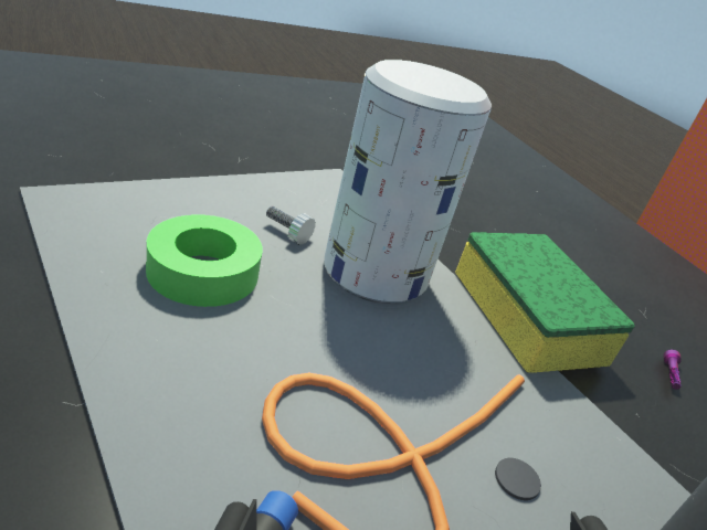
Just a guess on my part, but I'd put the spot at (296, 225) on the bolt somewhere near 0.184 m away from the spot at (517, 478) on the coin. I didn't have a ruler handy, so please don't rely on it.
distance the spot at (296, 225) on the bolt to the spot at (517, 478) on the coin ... 0.19 m
